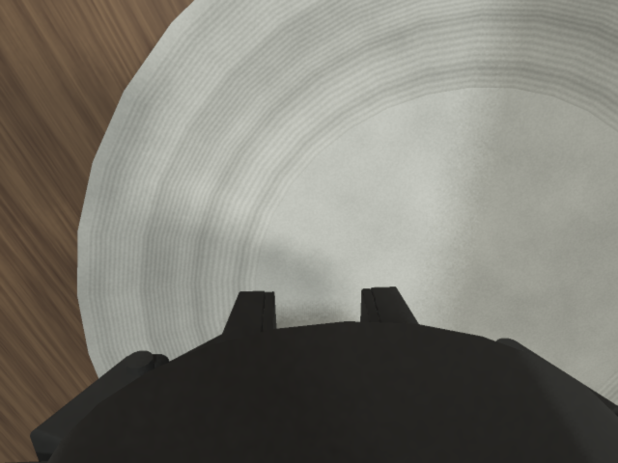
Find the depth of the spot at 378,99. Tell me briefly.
Roughly 0.154 m from the viewpoint.

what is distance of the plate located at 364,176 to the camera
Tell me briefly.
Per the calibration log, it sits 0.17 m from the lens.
That's given as 0.17 m.

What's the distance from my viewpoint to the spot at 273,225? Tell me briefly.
Depth: 0.177 m.

